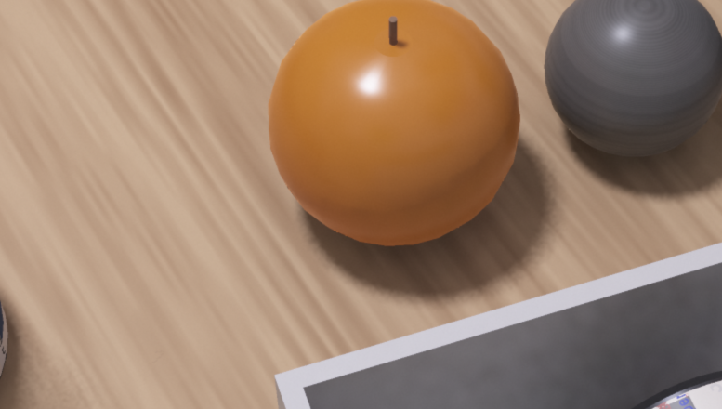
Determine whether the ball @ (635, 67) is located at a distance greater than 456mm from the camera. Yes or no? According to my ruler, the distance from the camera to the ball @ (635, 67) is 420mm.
No

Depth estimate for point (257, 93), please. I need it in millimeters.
474

